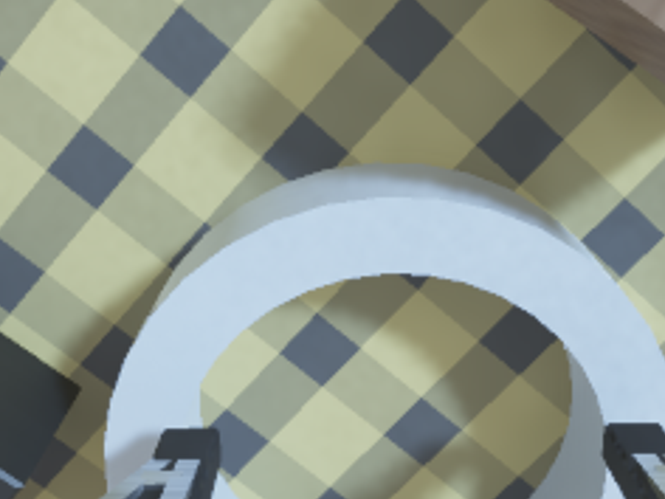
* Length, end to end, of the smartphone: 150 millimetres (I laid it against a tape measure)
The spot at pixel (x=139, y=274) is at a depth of 165 millimetres.
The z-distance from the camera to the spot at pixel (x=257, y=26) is 150 millimetres.
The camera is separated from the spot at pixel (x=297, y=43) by 151 millimetres.
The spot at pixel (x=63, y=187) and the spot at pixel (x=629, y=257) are 109 millimetres apart.
